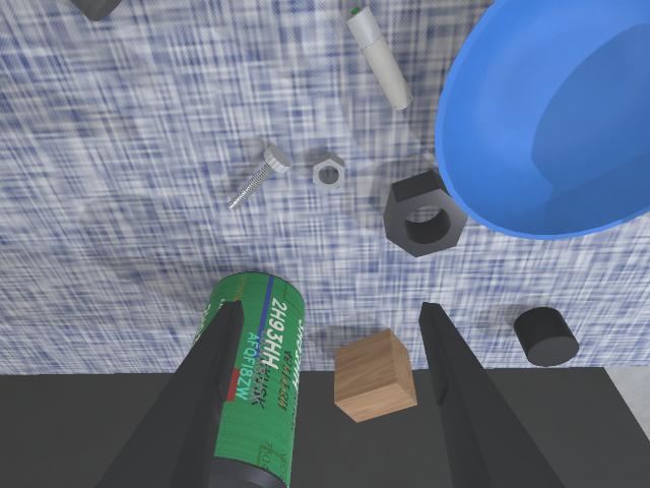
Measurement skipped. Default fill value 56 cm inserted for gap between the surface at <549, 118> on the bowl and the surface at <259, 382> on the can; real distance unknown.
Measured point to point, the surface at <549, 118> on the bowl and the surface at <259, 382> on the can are 18.8 cm apart.
